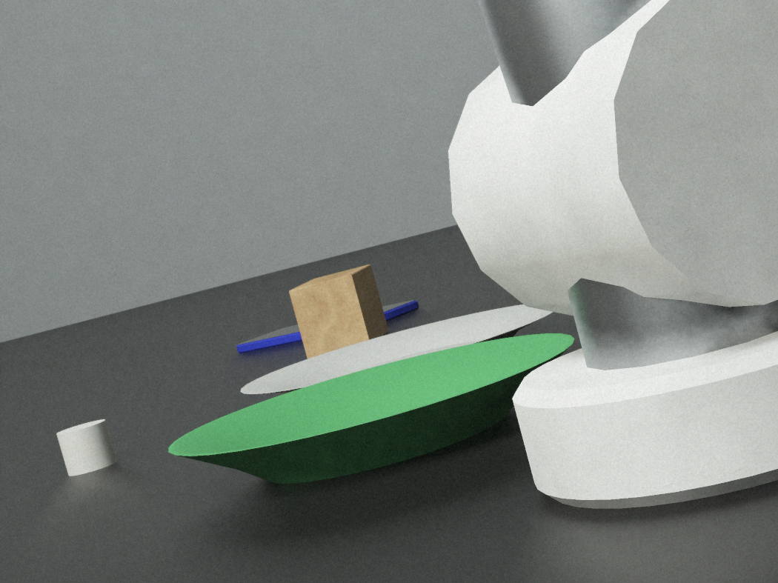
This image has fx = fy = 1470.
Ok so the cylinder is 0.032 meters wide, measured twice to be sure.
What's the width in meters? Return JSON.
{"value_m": 0.032}
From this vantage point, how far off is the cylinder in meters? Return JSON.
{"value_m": 0.983}
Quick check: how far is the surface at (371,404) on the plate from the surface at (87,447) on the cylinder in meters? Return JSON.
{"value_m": 0.237}
